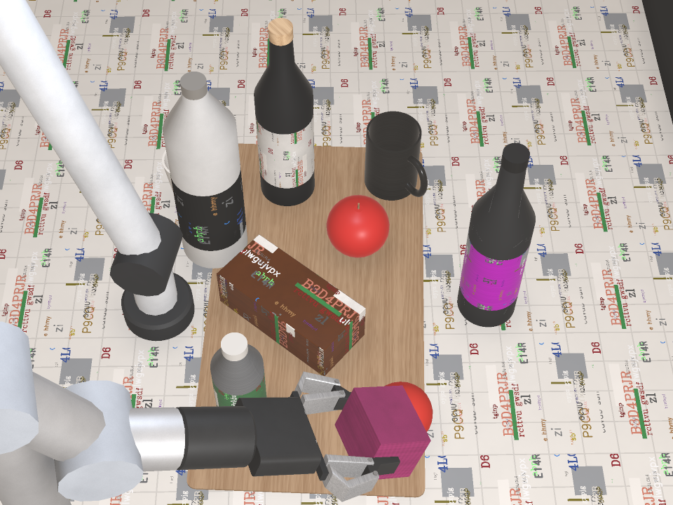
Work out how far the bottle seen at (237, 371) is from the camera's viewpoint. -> 50.9 in.
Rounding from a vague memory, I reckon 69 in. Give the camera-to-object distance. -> 50.9 in.
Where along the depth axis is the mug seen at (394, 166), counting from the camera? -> 60.7 in.
